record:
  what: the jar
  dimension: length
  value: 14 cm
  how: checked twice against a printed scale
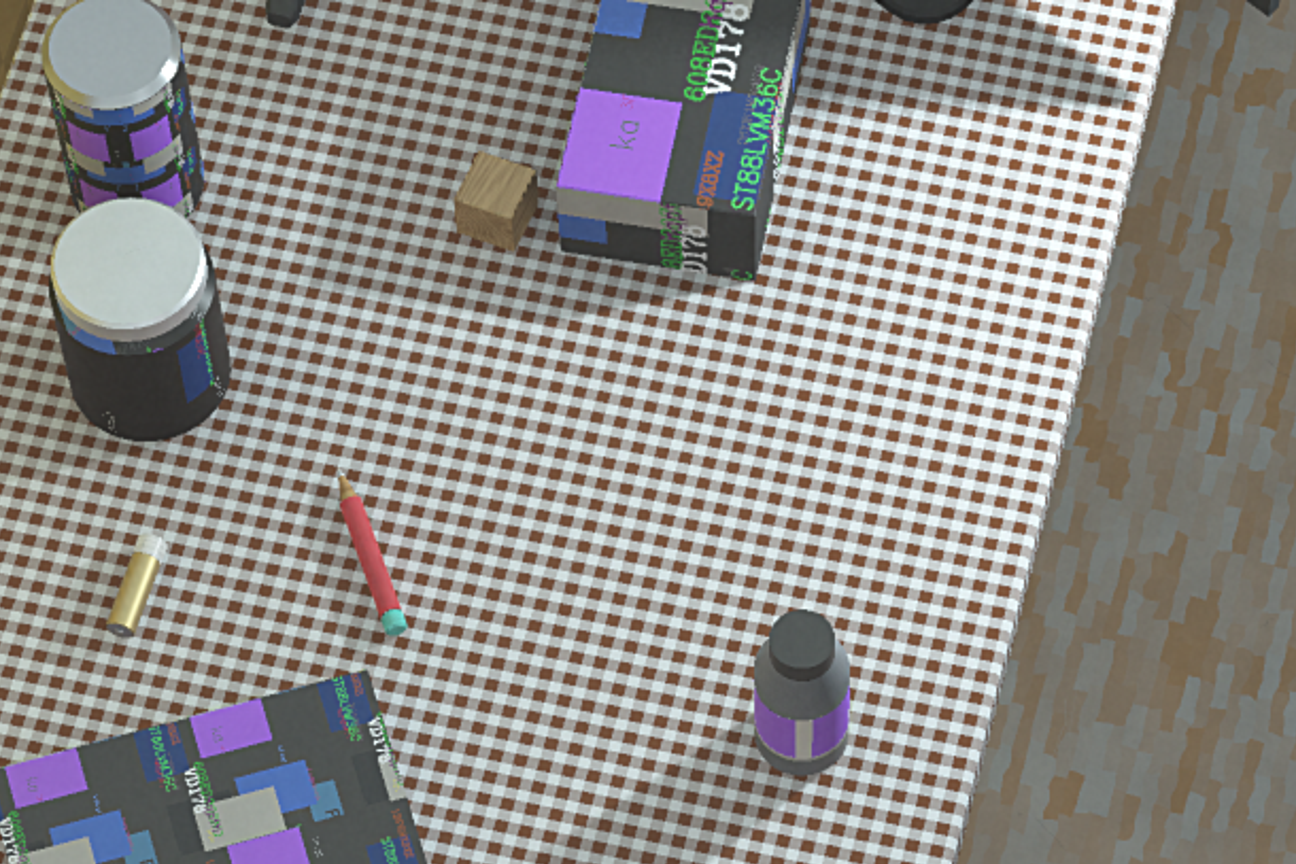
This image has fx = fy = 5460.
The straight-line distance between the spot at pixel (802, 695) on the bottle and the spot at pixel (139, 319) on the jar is 42 cm.
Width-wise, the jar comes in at 9 cm.
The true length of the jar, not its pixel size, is 14 cm.
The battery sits 302 cm from the camera.
